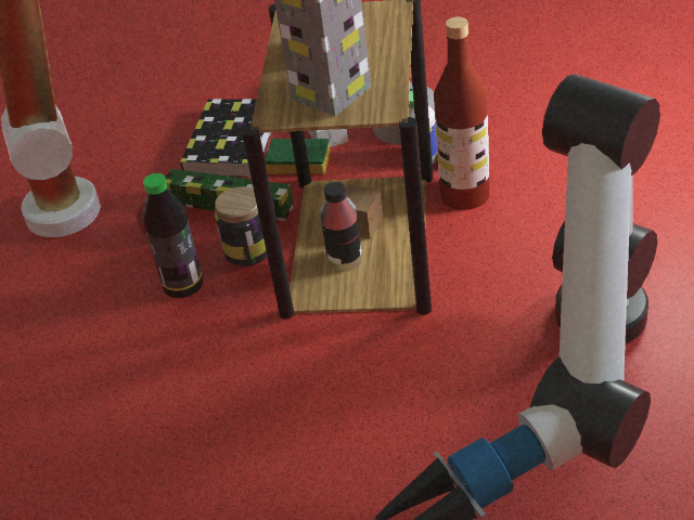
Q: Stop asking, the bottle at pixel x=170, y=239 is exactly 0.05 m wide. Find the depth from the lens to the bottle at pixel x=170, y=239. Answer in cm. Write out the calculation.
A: Physical span = 5.0 cm (your figure)
Edges: (148, 241), (189, 229)
Apparent span = sqrt((189 - 148)^2 + (241 - 229)^2) = 43 px
Focal length: about 1150 px
Depth = focal length * physical span / apparent span = 1150 * 5.0 / 43 = 133.7 cm
